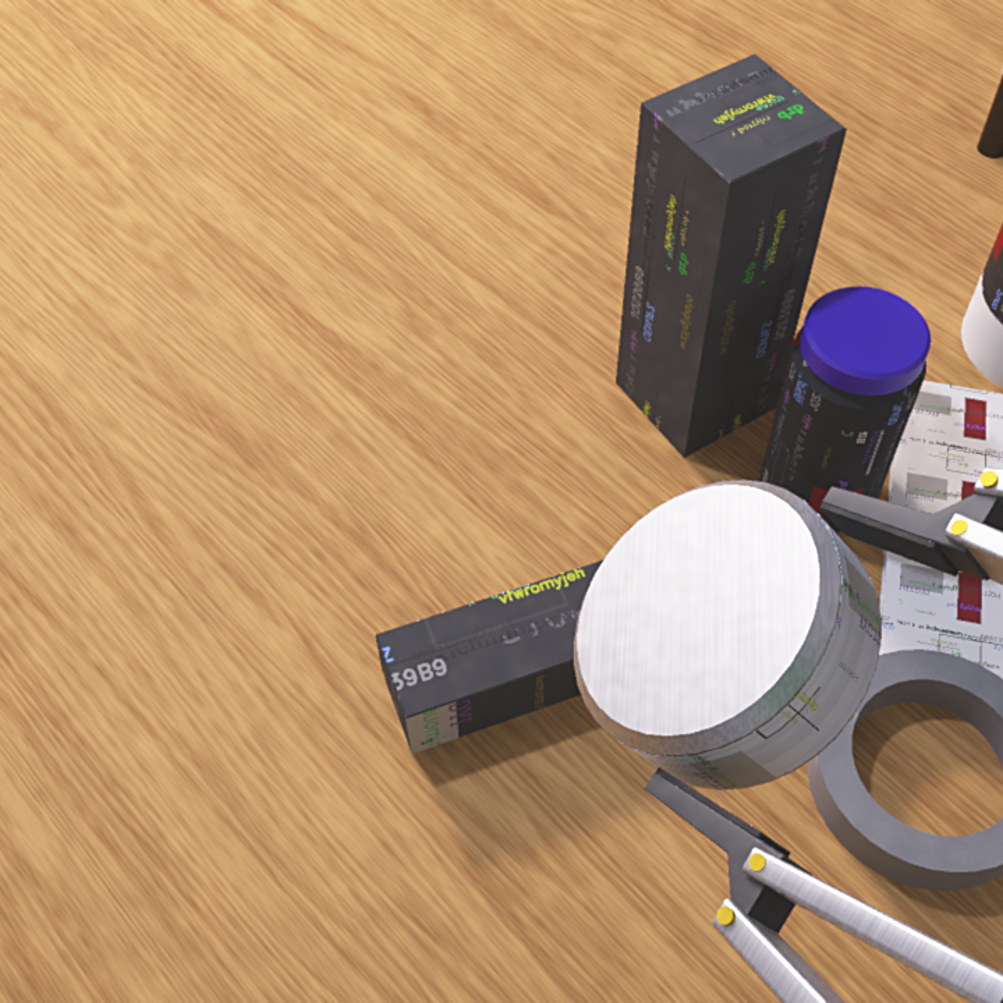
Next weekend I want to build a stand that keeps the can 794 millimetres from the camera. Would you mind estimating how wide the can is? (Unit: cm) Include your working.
Distance from the camera ≈ 35.3 cm
Opposite edges: (623, 743), (834, 532)
Apparent size = sqrt((834 - 623)^2 + (743 - 532)^2) = 298 px
Focal length ≈ 1300 px
Real size = distance from the camera * apparent size / focal length = 35.3 * 298 / 1300 = 8.1 cm
